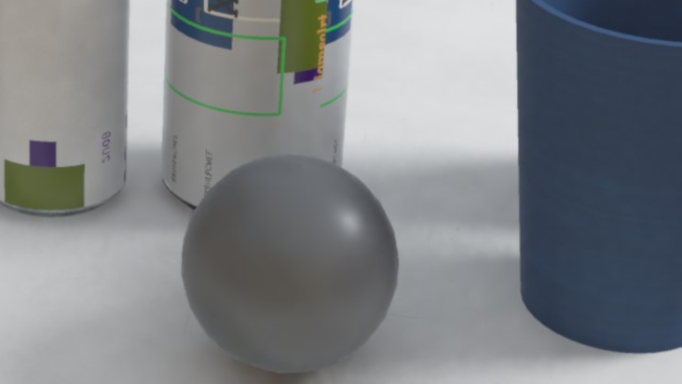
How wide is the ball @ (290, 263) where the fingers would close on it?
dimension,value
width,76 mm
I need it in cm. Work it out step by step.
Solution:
Real size = 7.6 cm (as stated)
Answer: 7.6 cm
